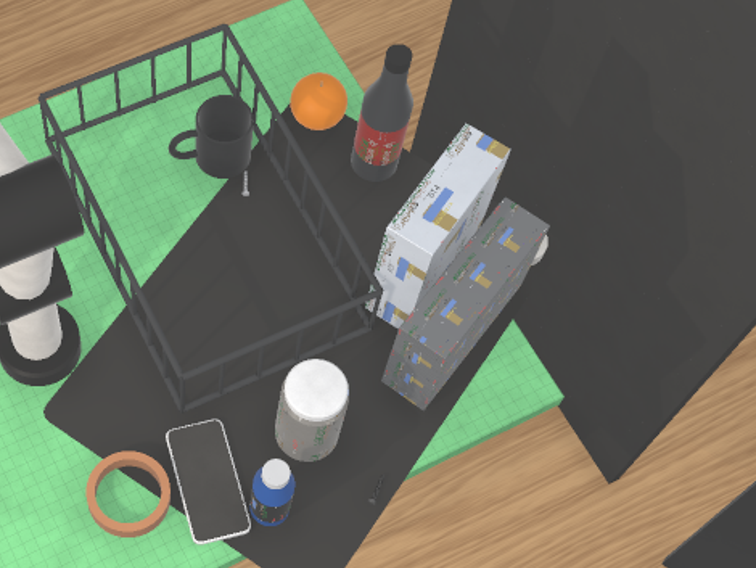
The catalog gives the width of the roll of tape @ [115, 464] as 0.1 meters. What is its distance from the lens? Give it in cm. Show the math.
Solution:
Real size = 10.0 cm (as stated)
Opposite edges: (87, 493), (169, 493)
Size in pixels = 169 - 87 = 82 px
Focal length ≈ 1390 px
Distance = focal length * real size / size in pixels = 1390 * 10.0 / 82 = 169.5 cm
